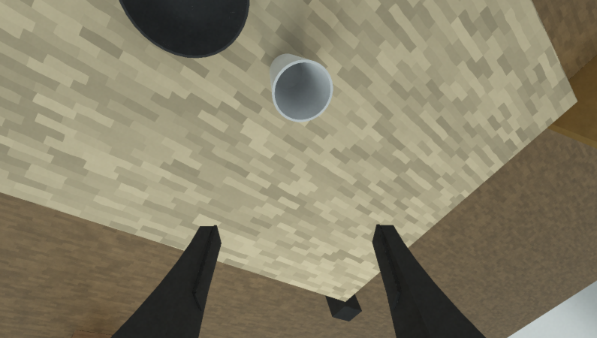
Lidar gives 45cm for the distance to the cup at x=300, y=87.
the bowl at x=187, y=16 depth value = 37.8cm
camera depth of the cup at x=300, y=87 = 45cm
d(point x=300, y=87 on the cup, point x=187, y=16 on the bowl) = 19cm
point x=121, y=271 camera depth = 166cm
